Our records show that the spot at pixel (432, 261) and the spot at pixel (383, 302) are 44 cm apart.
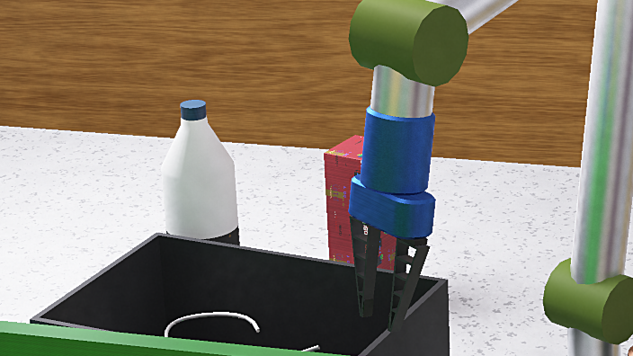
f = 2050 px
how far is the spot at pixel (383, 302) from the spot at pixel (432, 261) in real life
44 cm
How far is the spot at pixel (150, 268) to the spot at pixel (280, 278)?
approximately 17 cm
